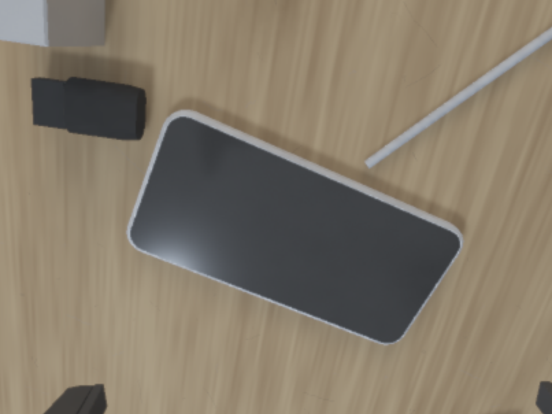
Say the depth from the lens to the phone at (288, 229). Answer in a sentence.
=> I'd estimate 201 mm.
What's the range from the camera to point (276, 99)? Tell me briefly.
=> Depth: 188 mm.
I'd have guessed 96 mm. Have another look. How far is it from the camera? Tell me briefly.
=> About 188 mm.
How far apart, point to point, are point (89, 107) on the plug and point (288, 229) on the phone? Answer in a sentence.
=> I get 99 mm.
